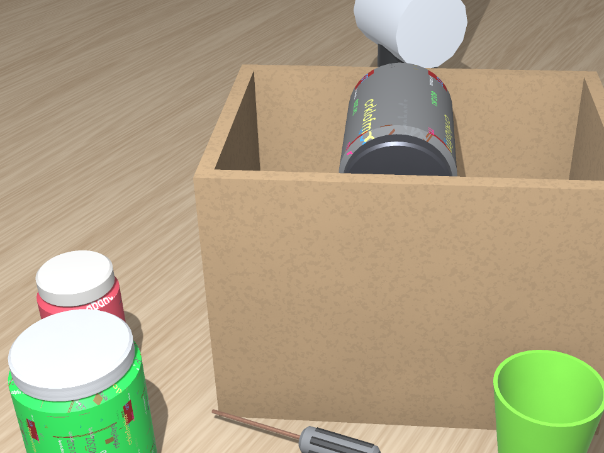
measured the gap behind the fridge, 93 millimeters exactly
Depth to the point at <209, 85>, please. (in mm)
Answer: 1291 millimeters
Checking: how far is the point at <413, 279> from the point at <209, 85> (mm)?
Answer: 731 millimeters
